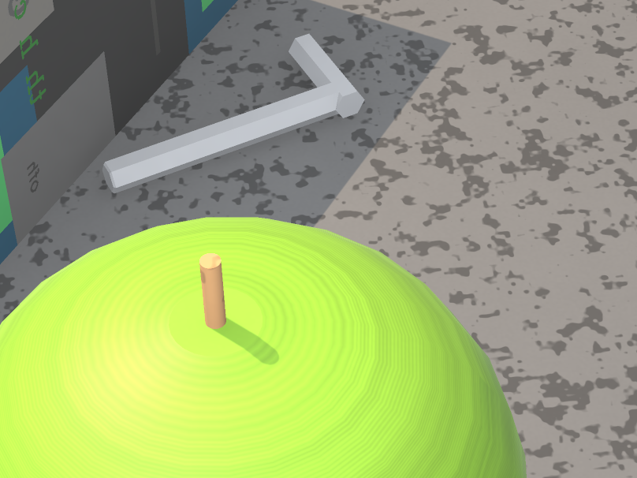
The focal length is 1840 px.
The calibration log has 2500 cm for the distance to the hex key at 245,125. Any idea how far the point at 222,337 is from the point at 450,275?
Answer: Around 11.2 cm
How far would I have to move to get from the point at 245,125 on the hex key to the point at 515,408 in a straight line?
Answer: Around 8 cm
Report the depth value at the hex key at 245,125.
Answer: About 34.4 cm, going by the photo. Is 2500 cm a typo?
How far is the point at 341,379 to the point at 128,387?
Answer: Around 2.5 cm
